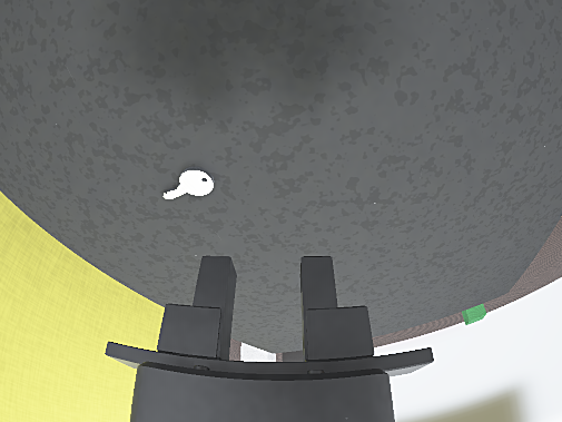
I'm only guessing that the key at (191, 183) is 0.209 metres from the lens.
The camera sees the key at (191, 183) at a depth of 0.17 metres.
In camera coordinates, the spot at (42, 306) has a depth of 0.375 metres.
